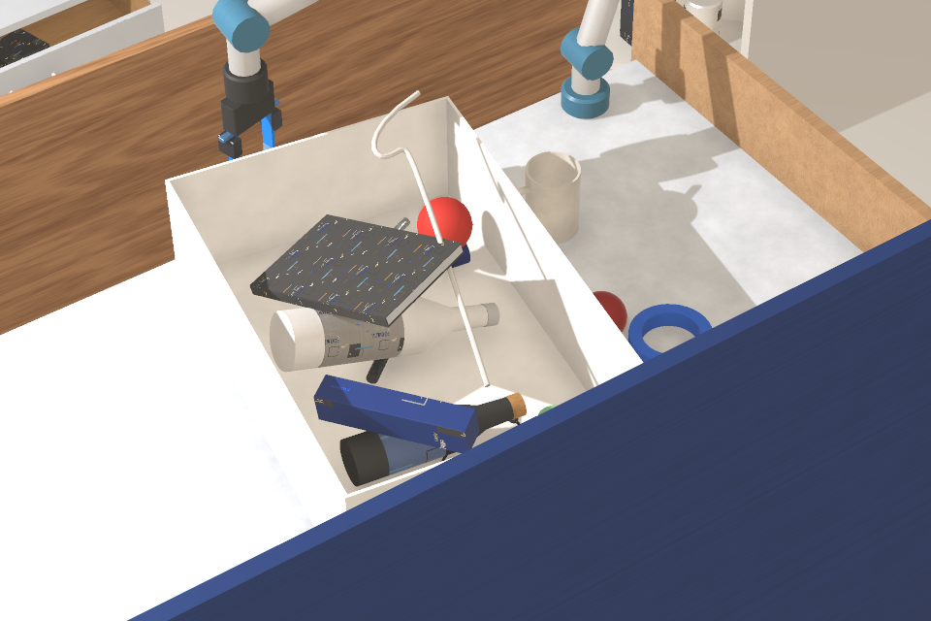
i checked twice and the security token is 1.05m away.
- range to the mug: 3.05m.
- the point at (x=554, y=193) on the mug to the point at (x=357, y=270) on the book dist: 0.34m.
